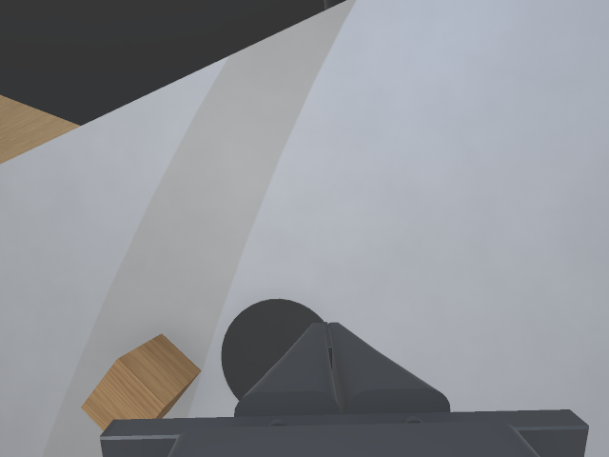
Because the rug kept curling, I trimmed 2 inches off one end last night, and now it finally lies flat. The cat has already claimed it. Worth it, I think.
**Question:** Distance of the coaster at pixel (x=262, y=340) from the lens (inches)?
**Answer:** The distance between the lens and the coaster at pixel (x=262, y=340) is 9.1 inches.

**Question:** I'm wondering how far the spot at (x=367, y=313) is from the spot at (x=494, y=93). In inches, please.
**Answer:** Between the spot at (x=494, y=93) and the spot at (x=367, y=313), the distance is 7.7 inches.

